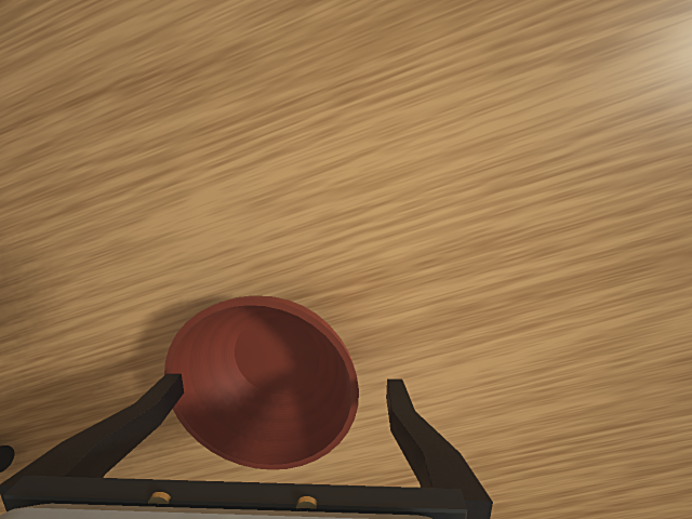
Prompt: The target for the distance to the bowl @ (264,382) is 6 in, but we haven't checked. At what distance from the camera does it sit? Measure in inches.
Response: The depth is 7 in.

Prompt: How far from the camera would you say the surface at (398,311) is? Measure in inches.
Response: It's about 6.5 in away.

